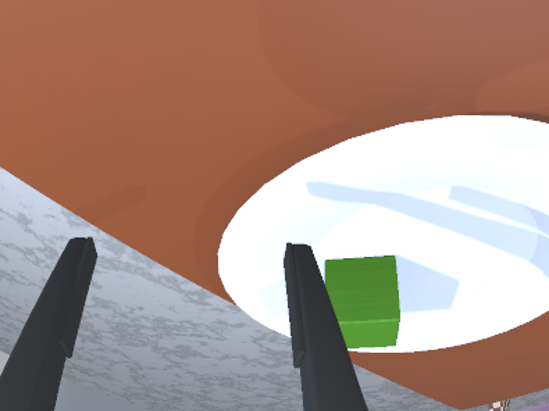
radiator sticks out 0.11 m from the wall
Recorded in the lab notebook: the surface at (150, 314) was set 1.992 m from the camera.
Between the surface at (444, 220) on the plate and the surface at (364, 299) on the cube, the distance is 0.057 m.
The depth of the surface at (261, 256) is 0.224 m.
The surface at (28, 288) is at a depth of 1.948 m.
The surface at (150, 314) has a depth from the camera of 1.992 m.
